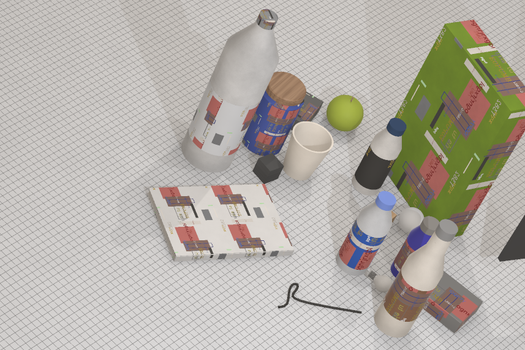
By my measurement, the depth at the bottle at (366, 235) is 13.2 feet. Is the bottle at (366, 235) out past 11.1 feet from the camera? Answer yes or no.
yes
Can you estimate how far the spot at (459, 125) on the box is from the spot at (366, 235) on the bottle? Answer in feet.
1 foot
